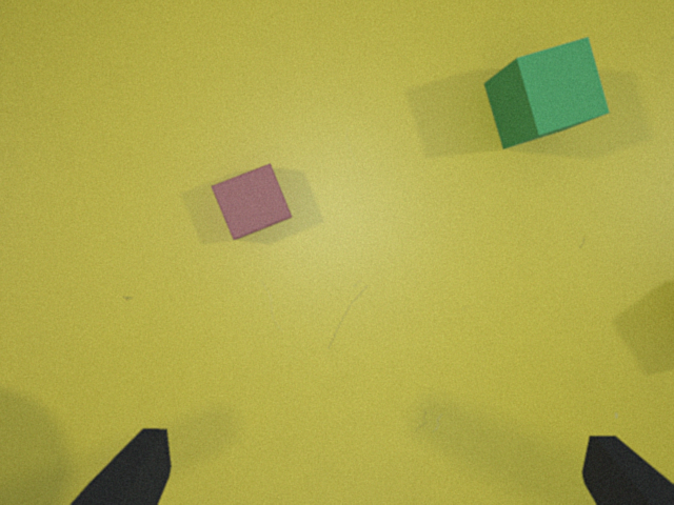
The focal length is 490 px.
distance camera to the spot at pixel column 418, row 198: 19 cm
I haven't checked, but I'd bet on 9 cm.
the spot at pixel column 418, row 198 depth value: 19 cm
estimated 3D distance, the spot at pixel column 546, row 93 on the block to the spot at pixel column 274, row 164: 10 cm
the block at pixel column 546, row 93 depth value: 16 cm
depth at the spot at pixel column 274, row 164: 18 cm
